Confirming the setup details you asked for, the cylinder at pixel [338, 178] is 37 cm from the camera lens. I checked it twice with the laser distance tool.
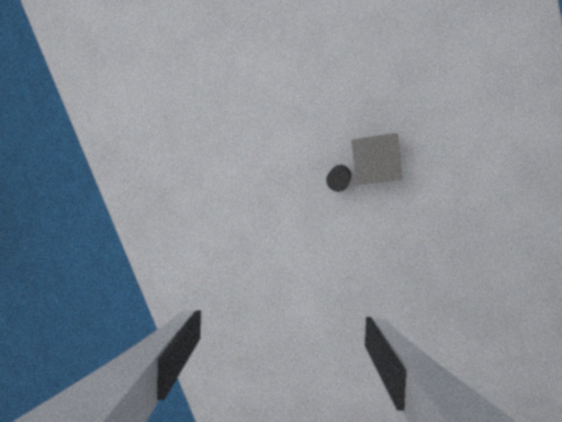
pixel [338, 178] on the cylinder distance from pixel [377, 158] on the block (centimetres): 4.4
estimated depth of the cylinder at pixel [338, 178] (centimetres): 37
